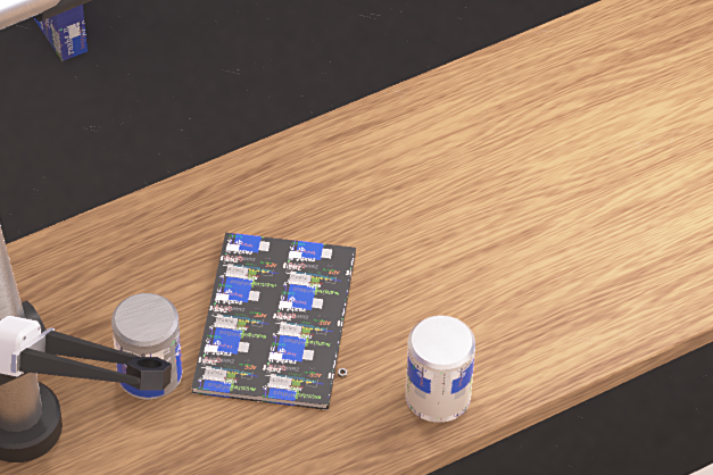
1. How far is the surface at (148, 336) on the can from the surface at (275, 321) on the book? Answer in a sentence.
Measured point to point, the surface at (148, 336) on the can and the surface at (275, 321) on the book are 20 centimetres apart.
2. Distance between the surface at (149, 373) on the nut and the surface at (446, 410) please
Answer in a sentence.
In the real scene, the surface at (149, 373) on the nut and the surface at (446, 410) are separated by 48 centimetres, point to point.
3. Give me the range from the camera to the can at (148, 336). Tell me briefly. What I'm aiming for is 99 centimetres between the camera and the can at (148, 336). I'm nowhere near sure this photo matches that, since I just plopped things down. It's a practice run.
The can at (148, 336) sits 268 centimetres from the camera.
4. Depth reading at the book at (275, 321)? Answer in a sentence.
Relative to the camera, the book at (275, 321) sits at a depth of 282 centimetres.
